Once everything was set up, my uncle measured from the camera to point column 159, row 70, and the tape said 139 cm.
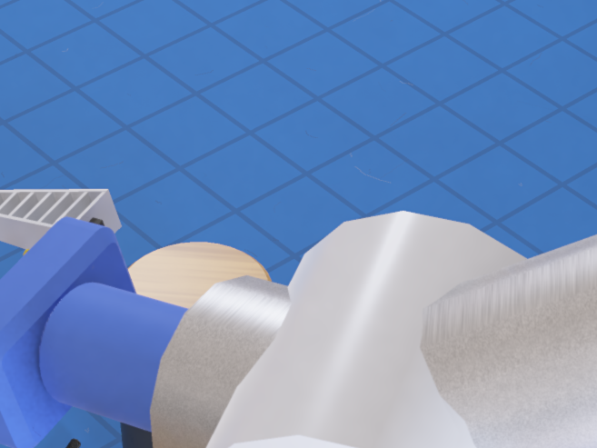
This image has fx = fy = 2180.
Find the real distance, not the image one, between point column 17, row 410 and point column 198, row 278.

24 cm

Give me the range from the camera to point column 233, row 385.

72 cm

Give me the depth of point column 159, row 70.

139 cm

